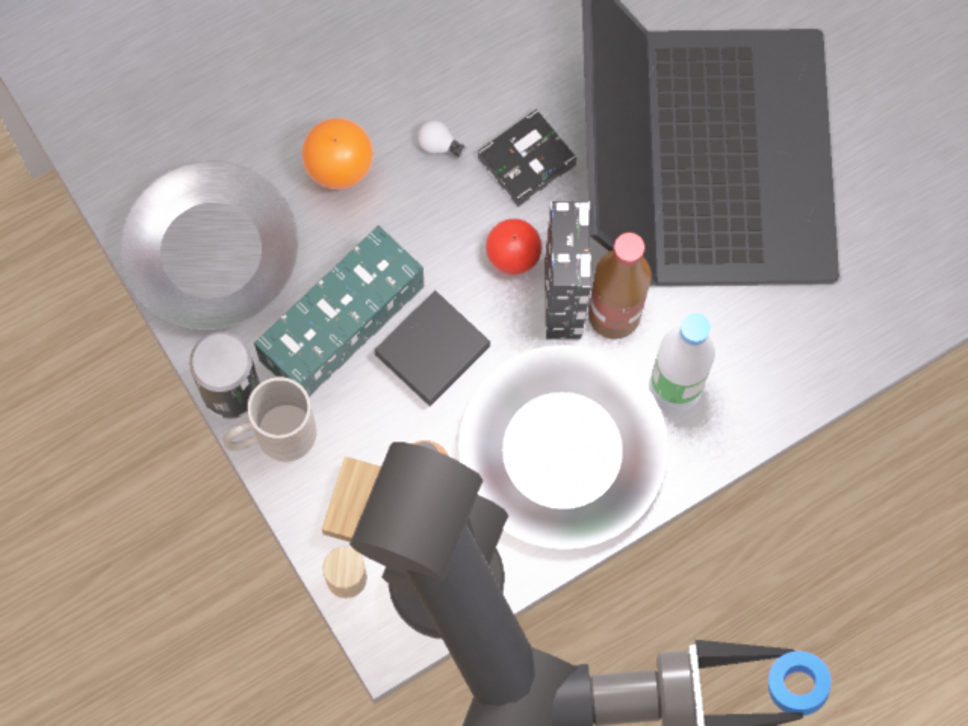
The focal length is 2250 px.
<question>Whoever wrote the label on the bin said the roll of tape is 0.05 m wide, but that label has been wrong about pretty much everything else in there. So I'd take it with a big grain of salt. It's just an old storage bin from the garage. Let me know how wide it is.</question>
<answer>0.06 m</answer>
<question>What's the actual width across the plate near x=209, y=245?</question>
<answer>0.2 m</answer>
